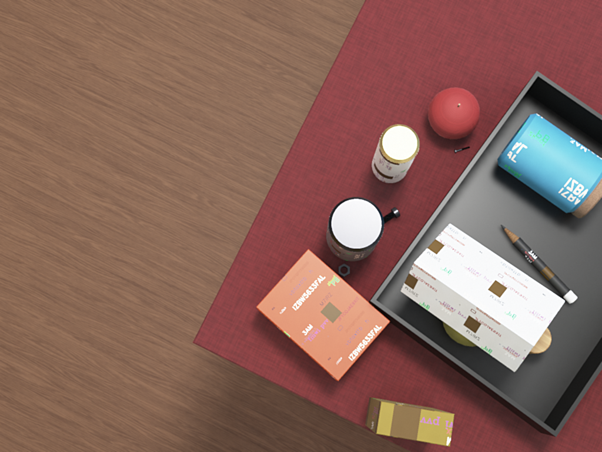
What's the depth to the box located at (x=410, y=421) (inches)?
~41.9in.
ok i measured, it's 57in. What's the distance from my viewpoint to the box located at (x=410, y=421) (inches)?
57in.
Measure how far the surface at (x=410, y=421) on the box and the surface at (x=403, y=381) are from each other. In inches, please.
~10in.
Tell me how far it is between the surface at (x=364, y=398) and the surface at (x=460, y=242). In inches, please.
~14.1in.
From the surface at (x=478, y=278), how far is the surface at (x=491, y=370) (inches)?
~9.9in.
